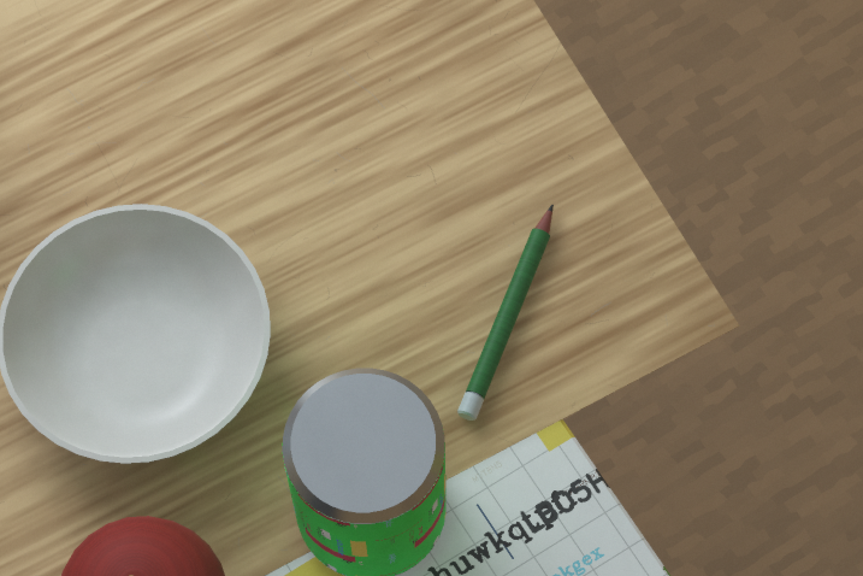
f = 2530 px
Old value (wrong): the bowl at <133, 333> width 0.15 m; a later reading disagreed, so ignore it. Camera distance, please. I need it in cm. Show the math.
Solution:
Physical size: about 13.5 cm
Edges: (37, 429), (229, 237)
Apparent size = sqrt((229 - 37)^2 + (429 - 237)^2) = 272 px
Distance = focal length * physical size / apparent size = 2530 * 13.5 / 272 = 125.6 cm
